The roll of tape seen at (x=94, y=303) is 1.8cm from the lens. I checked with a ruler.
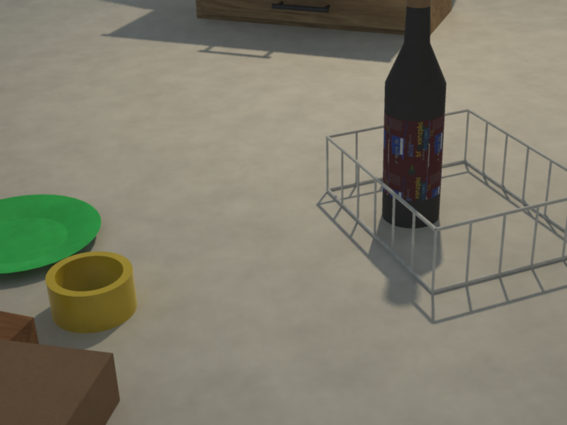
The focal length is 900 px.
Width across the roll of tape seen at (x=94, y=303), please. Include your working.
1.8cm can't be right, so I'll go by the picture.
Depth ≈ 99.4 cm
Edges: (49, 300), (134, 284)
Span in pixels = √((134 − 49)² + (300 − 284)²) = 86 px
Physical span = depth × span in pixels ÷ focal length = 99.4 × 86 ÷ 900 = 9.5 cm
